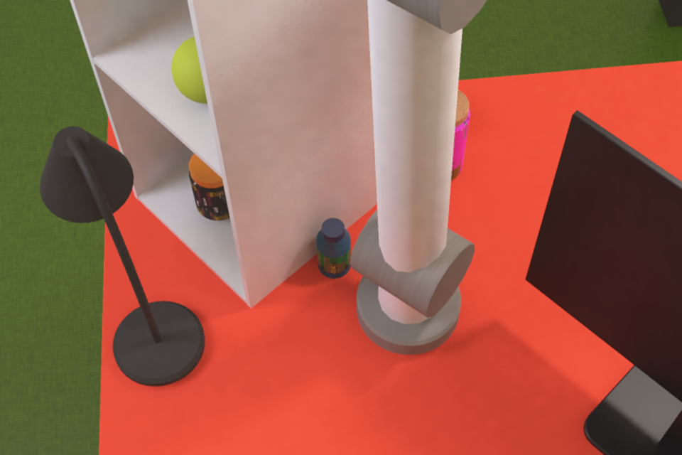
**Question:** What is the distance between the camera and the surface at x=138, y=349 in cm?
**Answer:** 130.4 centimetres

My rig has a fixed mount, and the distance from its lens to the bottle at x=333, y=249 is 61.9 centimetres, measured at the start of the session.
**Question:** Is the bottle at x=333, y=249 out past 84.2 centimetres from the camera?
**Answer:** no

